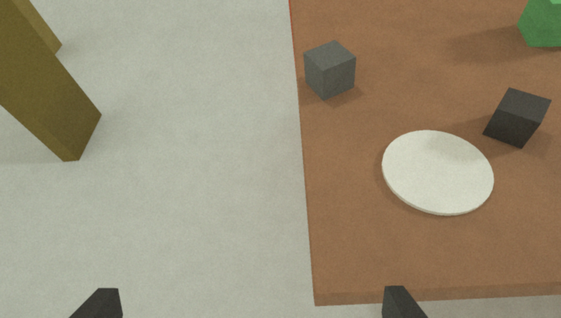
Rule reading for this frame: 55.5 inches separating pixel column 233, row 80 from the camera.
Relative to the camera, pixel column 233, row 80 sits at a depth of 55.5 inches.
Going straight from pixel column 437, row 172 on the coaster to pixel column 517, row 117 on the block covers 2.9 inches.
